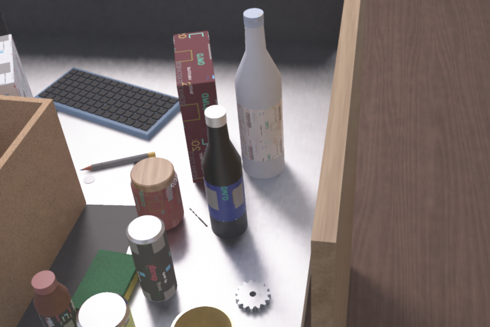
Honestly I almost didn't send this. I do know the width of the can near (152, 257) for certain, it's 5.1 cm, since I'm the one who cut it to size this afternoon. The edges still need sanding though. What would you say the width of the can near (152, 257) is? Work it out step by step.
Actual size ≈ 5.1 cm (from the question)
So the width is 5.1 cm.
